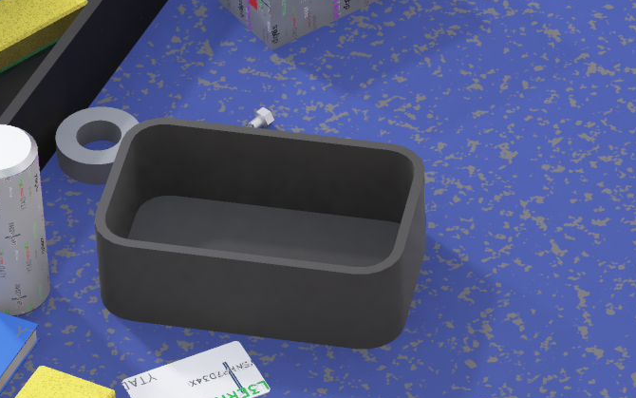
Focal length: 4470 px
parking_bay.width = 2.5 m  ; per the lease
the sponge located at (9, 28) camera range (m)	3.2
